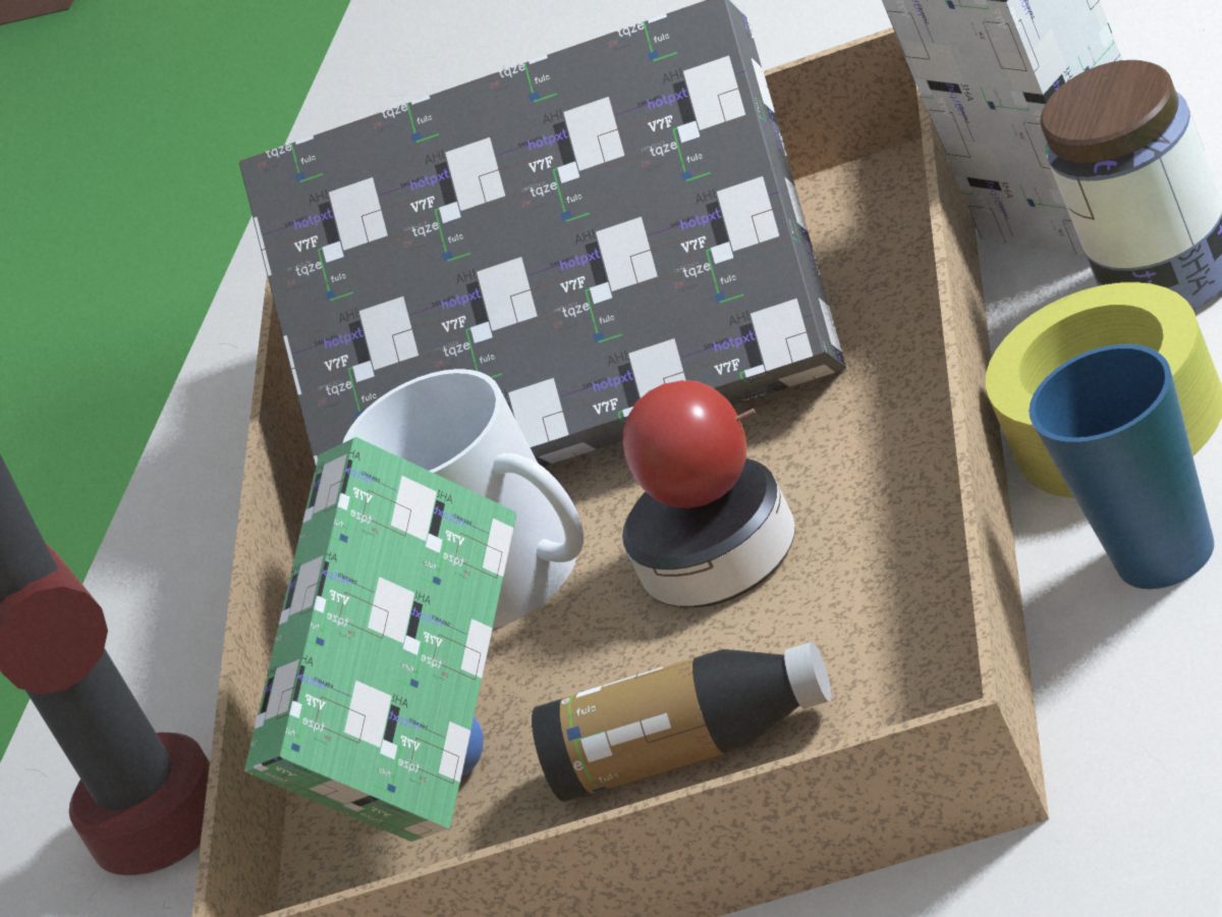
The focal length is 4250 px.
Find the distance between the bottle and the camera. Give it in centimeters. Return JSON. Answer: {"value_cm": 204}
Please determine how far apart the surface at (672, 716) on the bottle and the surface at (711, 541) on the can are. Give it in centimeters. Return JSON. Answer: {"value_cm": 13}
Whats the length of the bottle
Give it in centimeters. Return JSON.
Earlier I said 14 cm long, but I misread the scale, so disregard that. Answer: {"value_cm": 15}
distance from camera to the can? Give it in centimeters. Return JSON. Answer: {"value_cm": 215}
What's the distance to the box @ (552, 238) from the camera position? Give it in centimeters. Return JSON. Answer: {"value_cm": 228}
